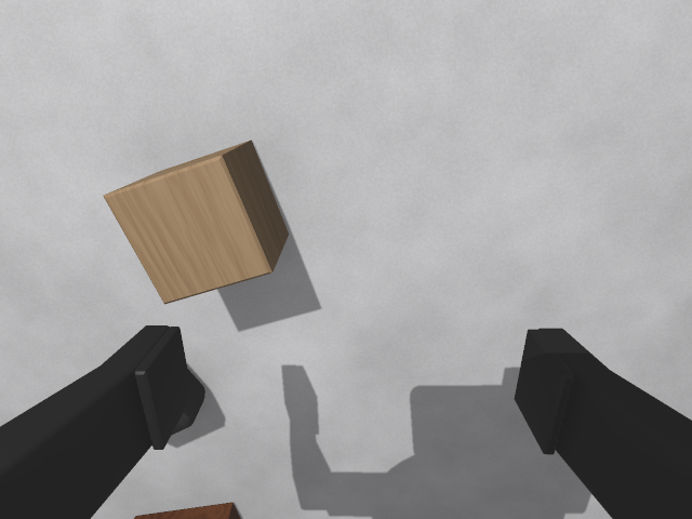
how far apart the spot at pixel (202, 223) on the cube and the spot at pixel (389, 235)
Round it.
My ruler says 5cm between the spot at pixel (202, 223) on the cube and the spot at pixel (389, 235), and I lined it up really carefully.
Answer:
5cm
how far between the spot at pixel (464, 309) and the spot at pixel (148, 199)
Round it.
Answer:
9cm
